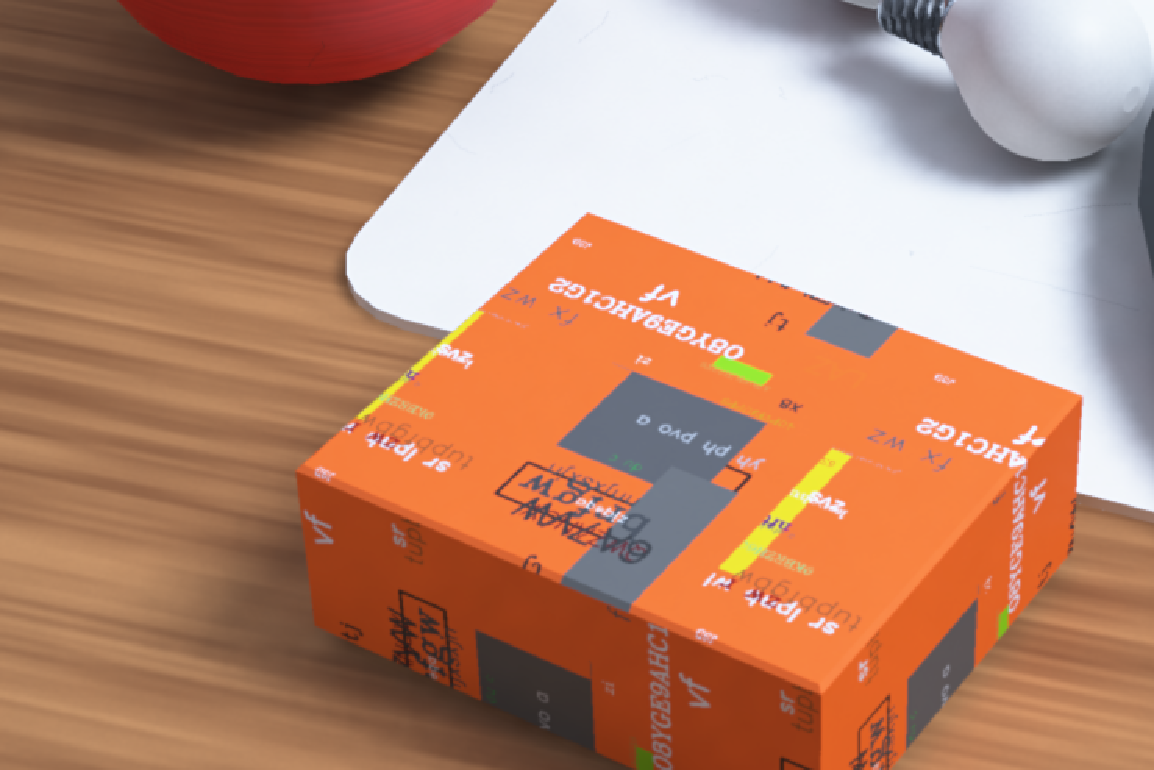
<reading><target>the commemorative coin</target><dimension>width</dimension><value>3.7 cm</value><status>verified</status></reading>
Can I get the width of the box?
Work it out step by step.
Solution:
Depth: about 45.9 cm
Edges: (402, 377), (993, 643)
Apparent size = sqrt((993 - 402)^2 + (643 - 377)^2) = 648 px
Focal length: about 3390 px
Physical size = depth * apparent size / focal length = 45.9 * 648 / 3390 = 8.8 cm
